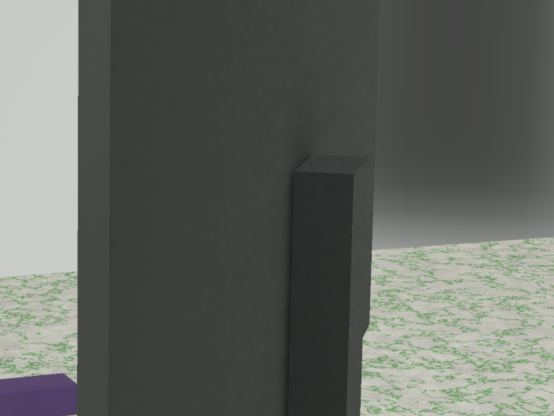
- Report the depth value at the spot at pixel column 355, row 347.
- 708 mm
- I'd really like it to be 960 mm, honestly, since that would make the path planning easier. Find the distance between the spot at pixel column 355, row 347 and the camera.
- 708 mm
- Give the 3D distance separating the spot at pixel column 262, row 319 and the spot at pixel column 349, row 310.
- 66 mm
